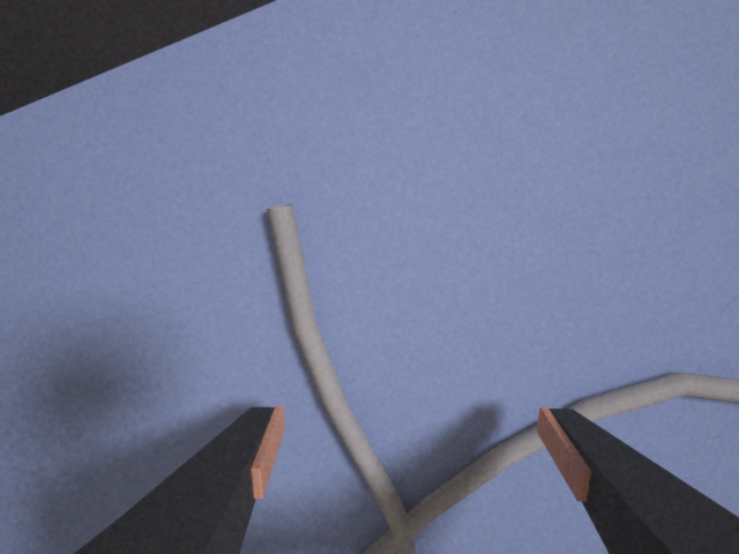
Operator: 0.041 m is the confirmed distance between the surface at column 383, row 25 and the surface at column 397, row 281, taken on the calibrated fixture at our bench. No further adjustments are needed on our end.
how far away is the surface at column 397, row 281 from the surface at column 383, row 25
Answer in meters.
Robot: 0.041
